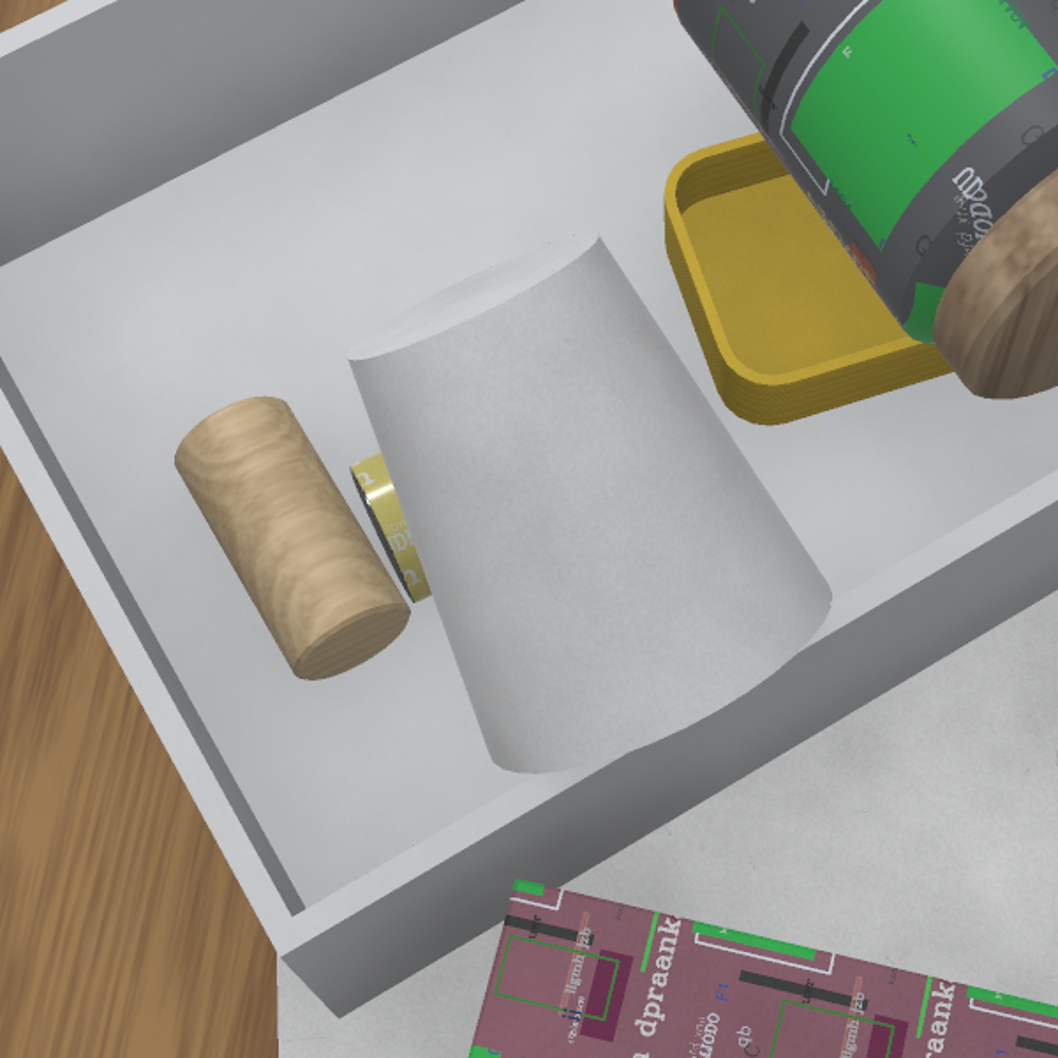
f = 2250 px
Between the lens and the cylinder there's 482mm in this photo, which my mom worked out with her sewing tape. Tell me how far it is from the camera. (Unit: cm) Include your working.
Distance ≈ 48.2 cm (from the question)
Answer: 48.2 cm
